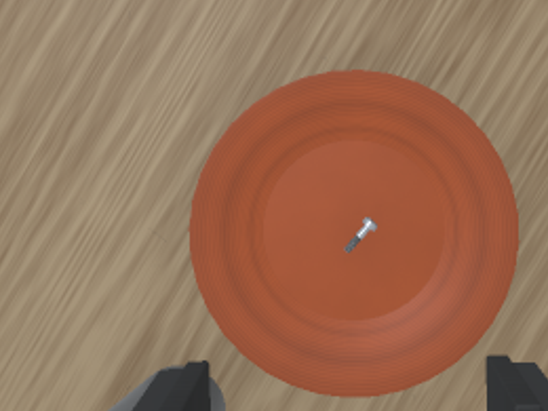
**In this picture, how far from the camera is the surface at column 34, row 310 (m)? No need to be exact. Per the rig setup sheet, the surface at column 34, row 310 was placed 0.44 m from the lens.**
0.44 m.

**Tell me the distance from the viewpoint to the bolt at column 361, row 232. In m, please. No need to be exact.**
~0.39 m.

